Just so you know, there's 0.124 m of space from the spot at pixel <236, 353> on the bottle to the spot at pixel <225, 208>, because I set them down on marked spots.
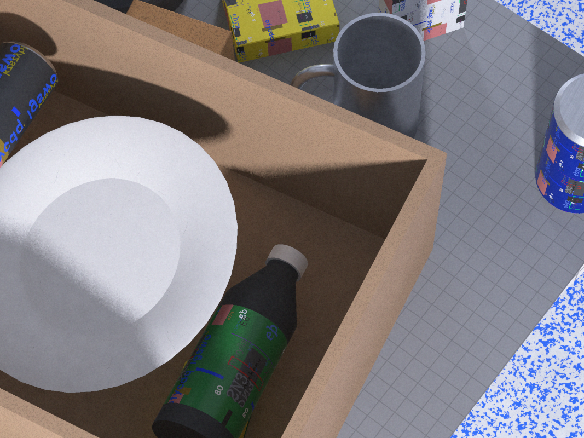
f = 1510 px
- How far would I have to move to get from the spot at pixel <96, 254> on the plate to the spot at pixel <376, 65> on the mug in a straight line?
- It comes to 0.348 m.
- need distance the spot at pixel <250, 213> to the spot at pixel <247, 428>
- It comes to 0.215 m.
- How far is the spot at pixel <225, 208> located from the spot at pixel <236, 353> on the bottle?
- Using the given value, 0.124 m.
